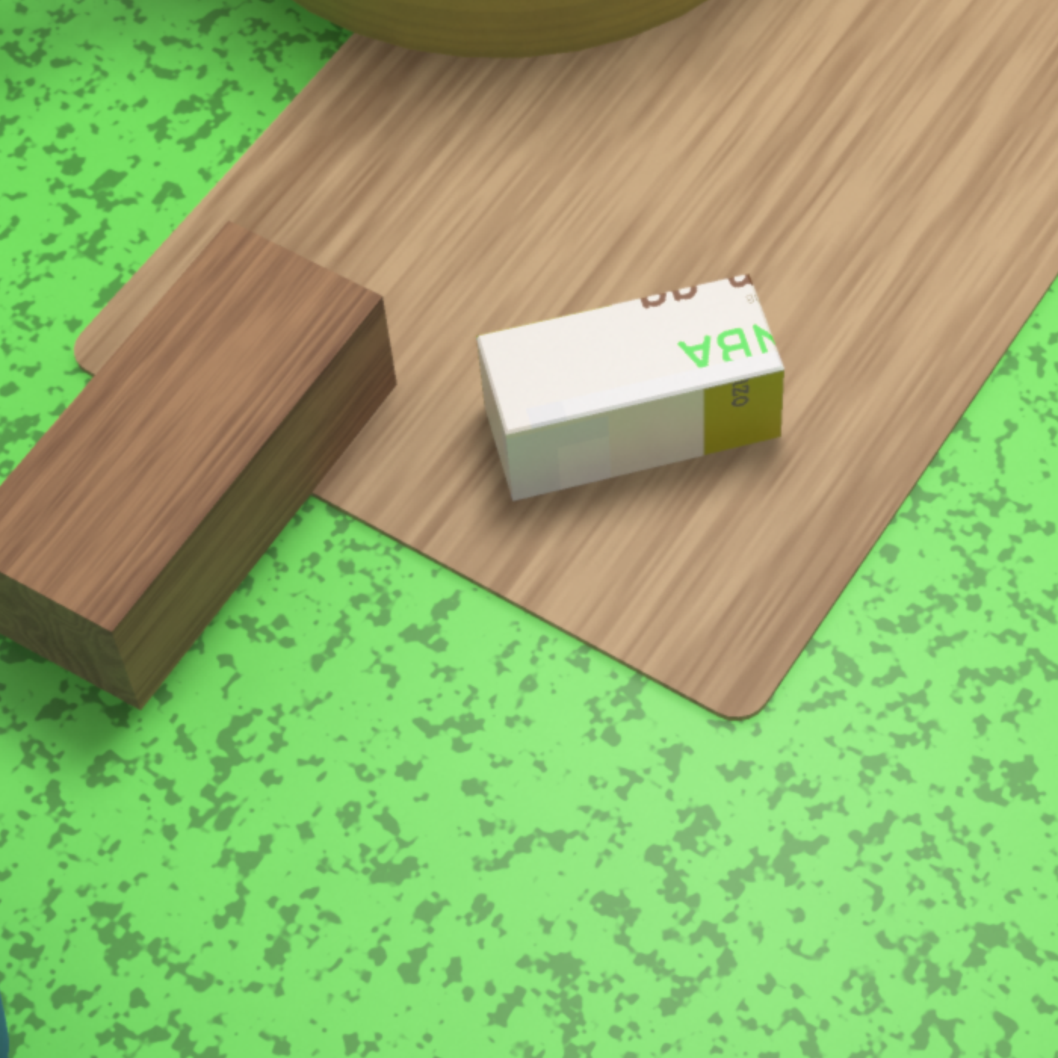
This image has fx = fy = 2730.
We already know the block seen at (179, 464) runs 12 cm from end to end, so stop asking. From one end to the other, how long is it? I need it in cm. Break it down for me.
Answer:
Actual size = 12.0 cm (from the question)
There's nothing to calculate: the length is 12.0 cm.
